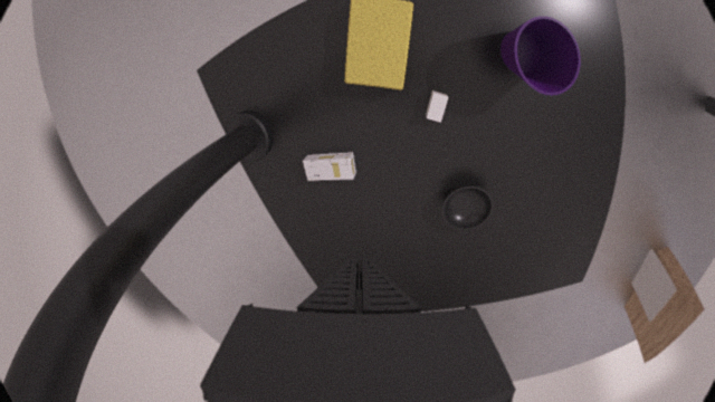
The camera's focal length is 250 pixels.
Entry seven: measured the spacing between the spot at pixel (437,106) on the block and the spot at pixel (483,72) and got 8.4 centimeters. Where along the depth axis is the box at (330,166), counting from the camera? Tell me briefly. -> Depth: 37.5 centimeters.
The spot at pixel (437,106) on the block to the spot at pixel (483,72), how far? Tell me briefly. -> Straight line: 8.4 centimeters.
